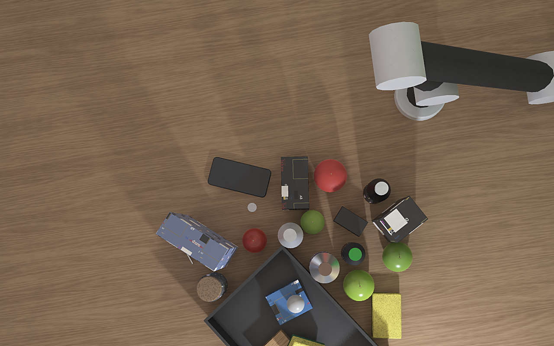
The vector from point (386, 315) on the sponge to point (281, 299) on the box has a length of 26cm.
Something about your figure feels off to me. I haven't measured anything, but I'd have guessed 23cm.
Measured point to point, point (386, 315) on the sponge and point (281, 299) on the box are 26cm apart.
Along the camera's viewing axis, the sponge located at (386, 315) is 146cm out.
